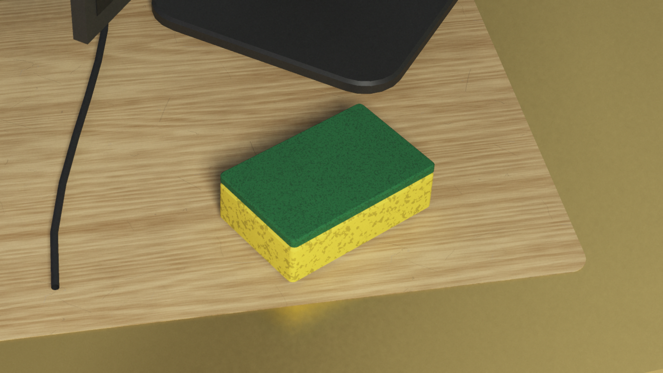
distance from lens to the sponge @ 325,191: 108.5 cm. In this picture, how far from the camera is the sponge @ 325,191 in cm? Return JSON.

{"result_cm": 108.5}

